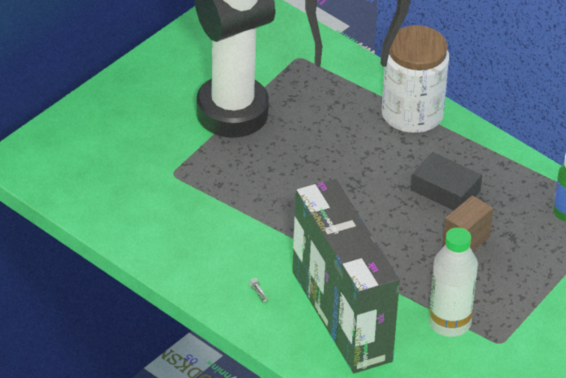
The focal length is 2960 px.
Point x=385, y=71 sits 391 centimeters from the camera.
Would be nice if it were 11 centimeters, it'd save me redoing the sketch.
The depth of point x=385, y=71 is 391 centimeters.
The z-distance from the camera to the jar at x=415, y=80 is 388 centimeters.
